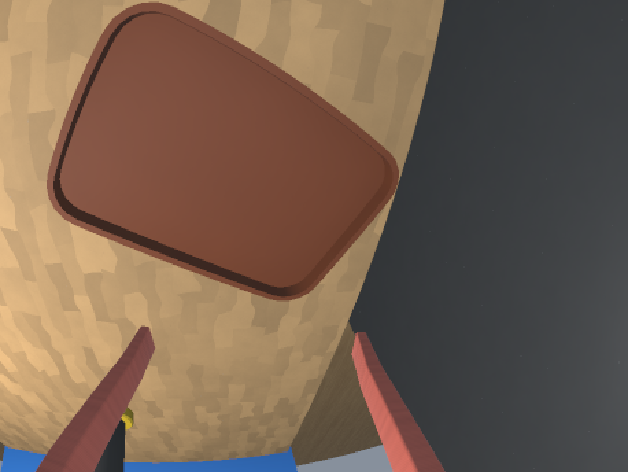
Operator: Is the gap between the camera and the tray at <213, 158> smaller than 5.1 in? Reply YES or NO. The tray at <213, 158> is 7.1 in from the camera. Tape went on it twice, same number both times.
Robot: NO
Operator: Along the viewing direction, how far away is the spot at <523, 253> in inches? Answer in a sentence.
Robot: The depth is 15 in.
